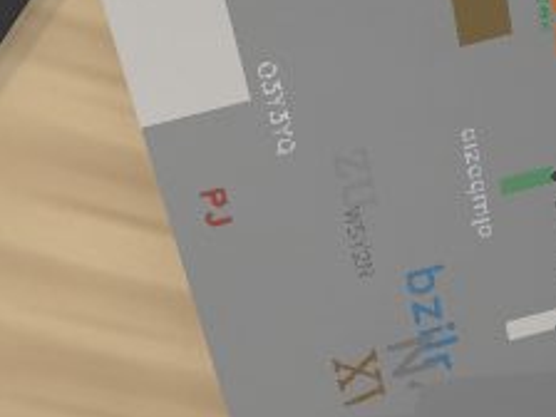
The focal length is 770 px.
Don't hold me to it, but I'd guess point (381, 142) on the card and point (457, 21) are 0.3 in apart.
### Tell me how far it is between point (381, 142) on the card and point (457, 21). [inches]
About 0.6 in.

